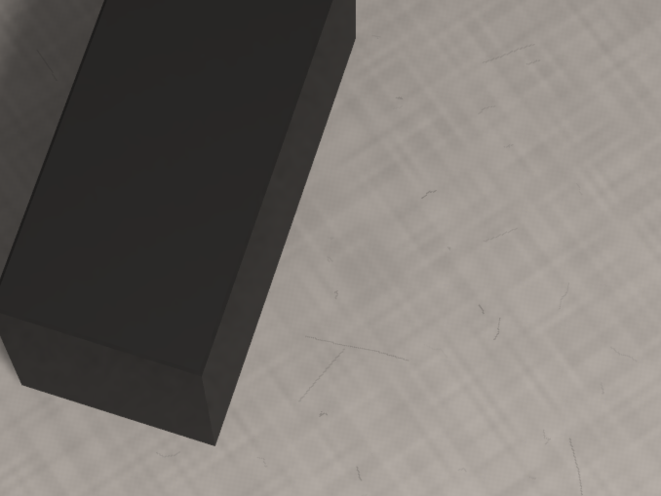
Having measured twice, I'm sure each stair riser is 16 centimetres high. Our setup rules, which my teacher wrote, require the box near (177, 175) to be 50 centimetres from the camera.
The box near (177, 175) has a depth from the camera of 67 centimetres.
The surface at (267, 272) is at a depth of 72 centimetres.
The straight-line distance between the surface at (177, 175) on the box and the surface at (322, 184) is 8 centimetres.
